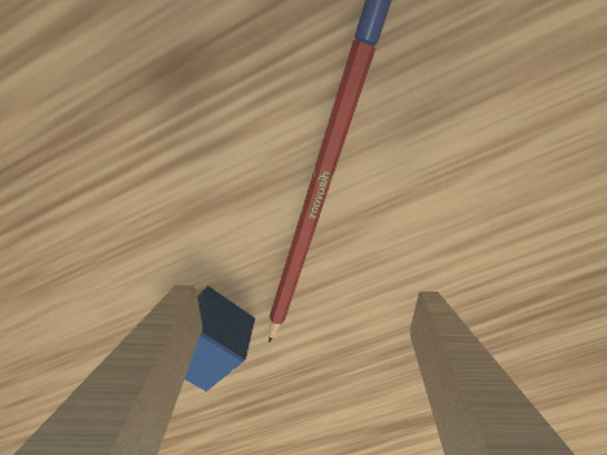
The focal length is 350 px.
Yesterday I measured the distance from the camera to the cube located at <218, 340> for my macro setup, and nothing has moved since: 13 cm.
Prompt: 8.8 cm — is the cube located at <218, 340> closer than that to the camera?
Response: No.

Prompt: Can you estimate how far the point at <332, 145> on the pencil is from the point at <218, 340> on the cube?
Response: About 8.2 cm.

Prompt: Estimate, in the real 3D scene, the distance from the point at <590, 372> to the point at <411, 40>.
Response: About 18 cm.

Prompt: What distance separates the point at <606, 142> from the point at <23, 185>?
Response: About 20.5 cm.

